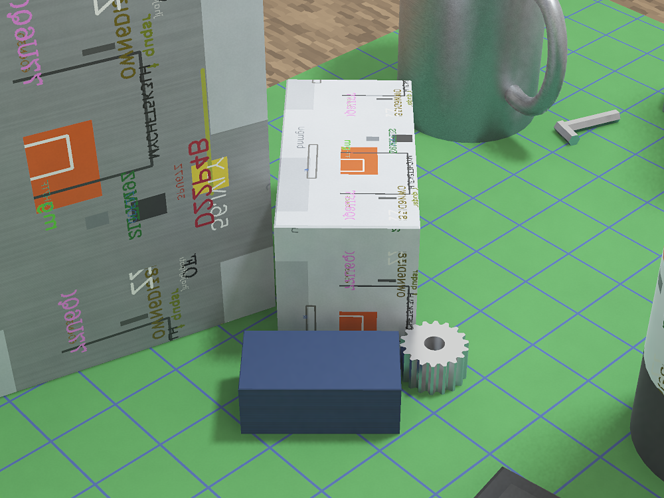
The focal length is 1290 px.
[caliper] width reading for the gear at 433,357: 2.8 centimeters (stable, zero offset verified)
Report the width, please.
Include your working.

Actual span ≈ 2.8 cm (as stated)
No estimate is needed, so the answer is 2.8 cm.
